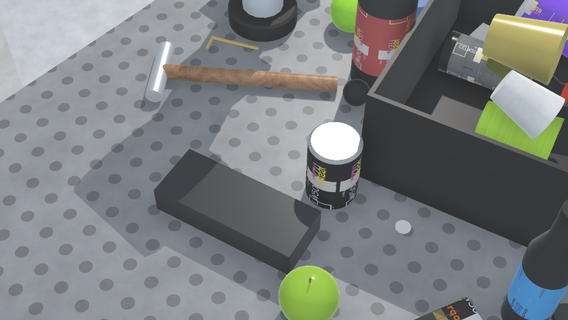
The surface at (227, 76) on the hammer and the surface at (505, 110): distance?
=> 43.3 cm
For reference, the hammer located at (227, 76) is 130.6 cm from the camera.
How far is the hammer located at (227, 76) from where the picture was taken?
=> 130.6 cm
